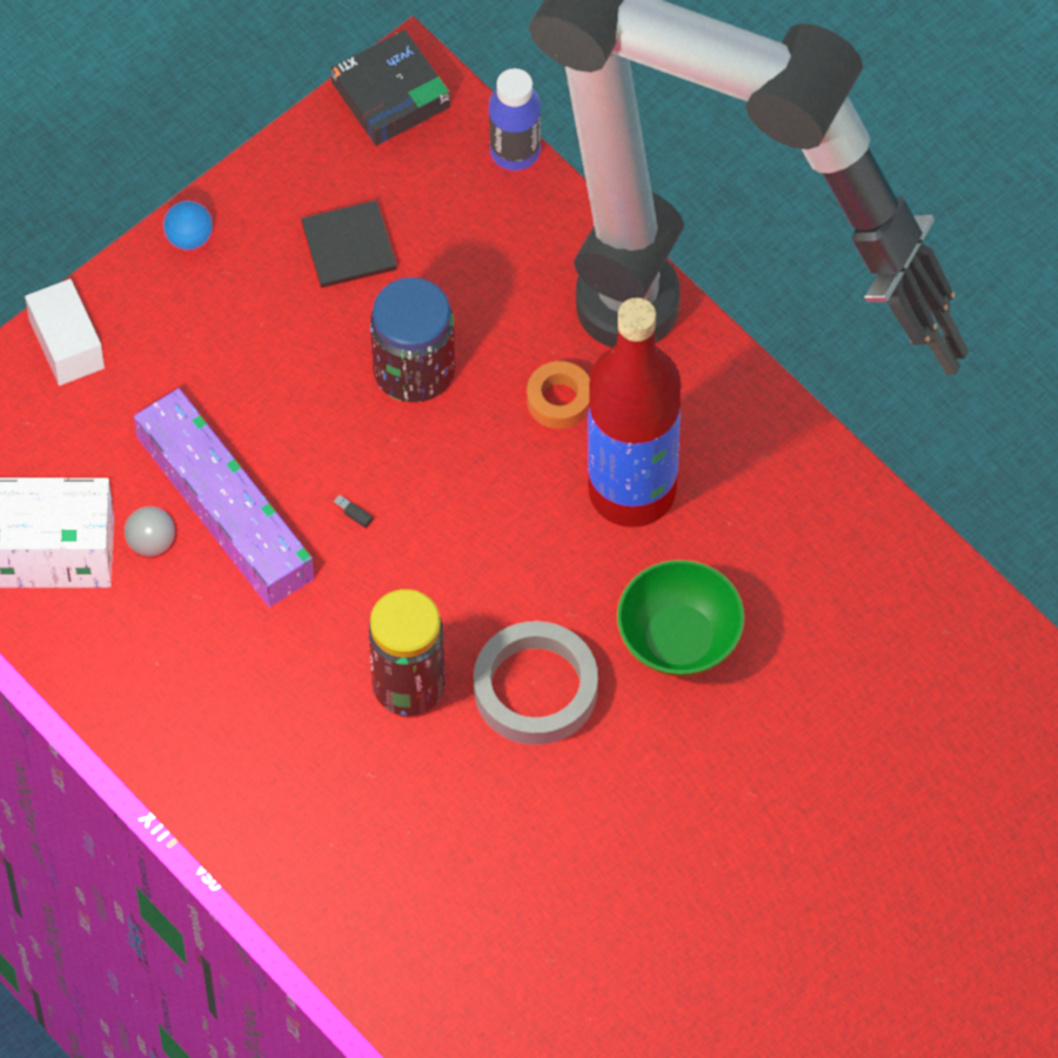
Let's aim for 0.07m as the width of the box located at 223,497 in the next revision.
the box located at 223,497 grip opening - 0.05m
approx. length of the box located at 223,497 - 0.21m
